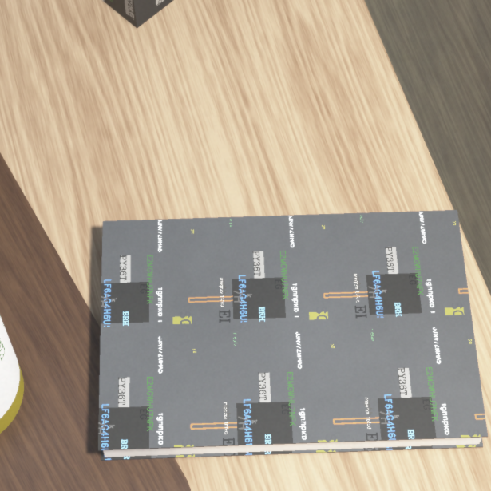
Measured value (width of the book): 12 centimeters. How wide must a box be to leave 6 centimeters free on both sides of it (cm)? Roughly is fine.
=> 24 centimeters
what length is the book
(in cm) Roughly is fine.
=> 18 centimeters
